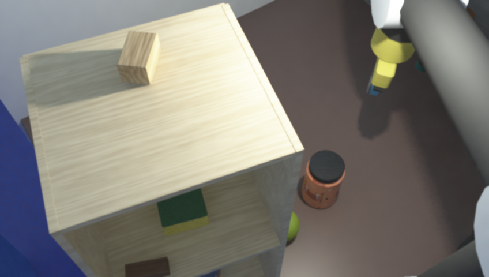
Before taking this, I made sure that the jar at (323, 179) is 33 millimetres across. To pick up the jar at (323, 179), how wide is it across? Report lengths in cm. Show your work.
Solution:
Real size = 3.3 cm, as given
No estimate is needed, so the answer is 3.3 cm.
